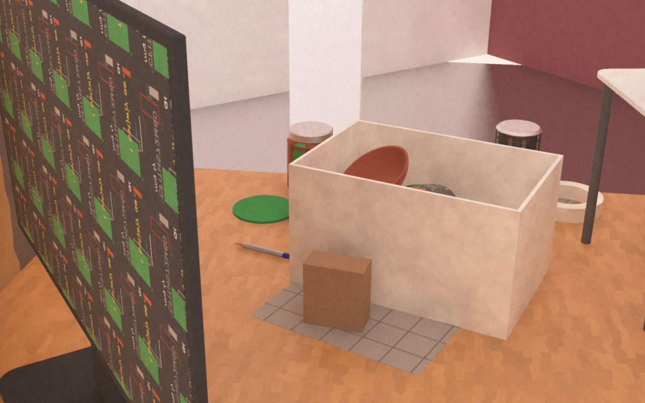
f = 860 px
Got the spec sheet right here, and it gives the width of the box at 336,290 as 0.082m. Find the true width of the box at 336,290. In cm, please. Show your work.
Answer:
Actual size ≈ 8.2 cm (given)
Answer: 8.2 cm
